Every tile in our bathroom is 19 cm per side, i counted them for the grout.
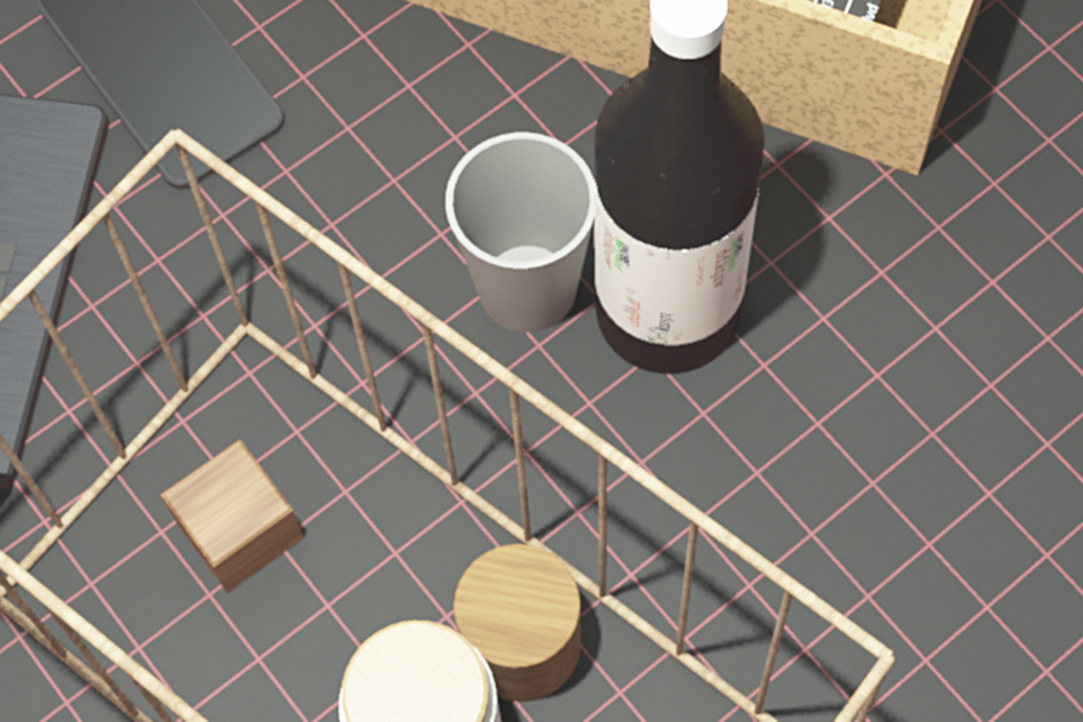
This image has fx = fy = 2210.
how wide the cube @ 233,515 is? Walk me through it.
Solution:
Depth ≈ 104.8 cm
Endpoints: (192, 545), (274, 486)
Span in the image = √((274 − 192)² + (545 − 486)²) = 101 px
Real span = depth × span in the image ÷ focal length = 104.8 × 101 ÷ 2210 = 4.8 cm
